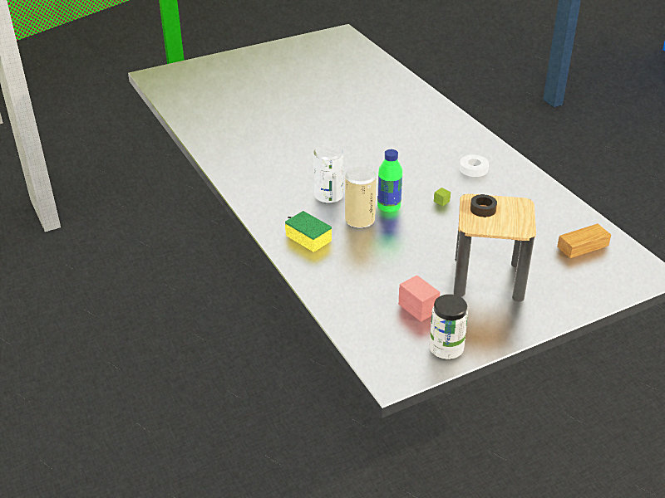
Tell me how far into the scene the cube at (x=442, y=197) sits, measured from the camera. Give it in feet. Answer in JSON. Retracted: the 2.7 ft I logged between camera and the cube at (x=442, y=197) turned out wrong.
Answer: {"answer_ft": 6.5}
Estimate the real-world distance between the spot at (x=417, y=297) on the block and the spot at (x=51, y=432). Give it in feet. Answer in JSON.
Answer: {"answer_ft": 4.5}
